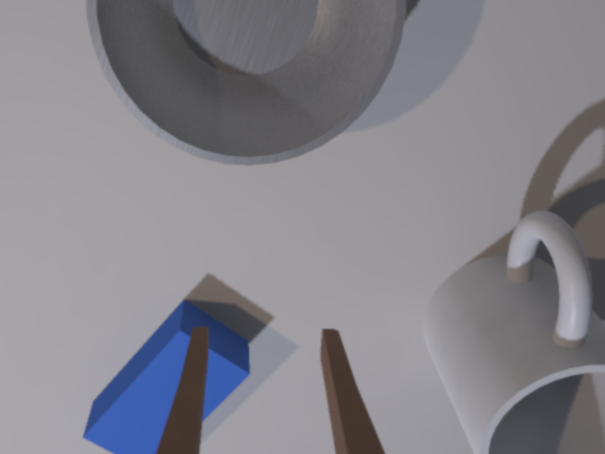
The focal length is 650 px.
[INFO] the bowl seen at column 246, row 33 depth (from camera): 226 millimeters.
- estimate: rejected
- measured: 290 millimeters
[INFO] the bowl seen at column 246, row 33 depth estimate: 290 millimeters.
